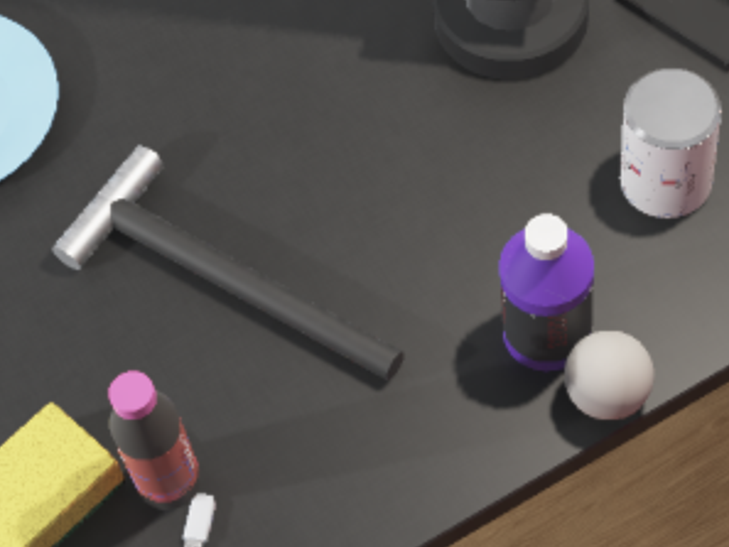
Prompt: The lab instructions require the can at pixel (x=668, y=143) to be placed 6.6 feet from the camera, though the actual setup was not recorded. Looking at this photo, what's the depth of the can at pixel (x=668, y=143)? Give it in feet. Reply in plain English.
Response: 4.9 feet.

